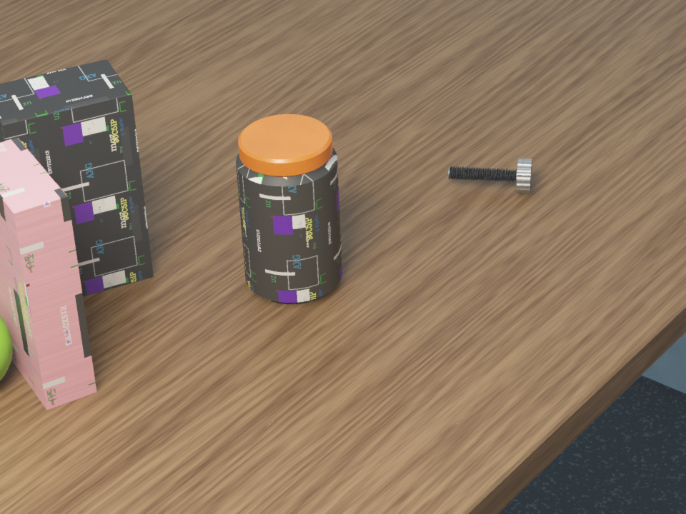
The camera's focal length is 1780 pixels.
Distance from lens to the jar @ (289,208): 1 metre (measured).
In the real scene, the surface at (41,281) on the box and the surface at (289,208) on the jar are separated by 0.15 metres, point to point.
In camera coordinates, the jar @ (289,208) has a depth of 1 metre.
